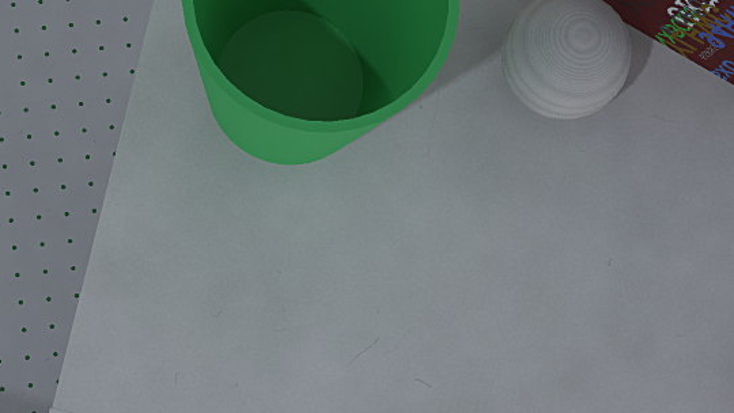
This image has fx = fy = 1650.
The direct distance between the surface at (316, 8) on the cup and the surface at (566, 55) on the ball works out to 8 centimetres.
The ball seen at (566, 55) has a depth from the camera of 50 centimetres.
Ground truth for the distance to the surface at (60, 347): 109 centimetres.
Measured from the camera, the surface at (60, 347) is 109 centimetres away.
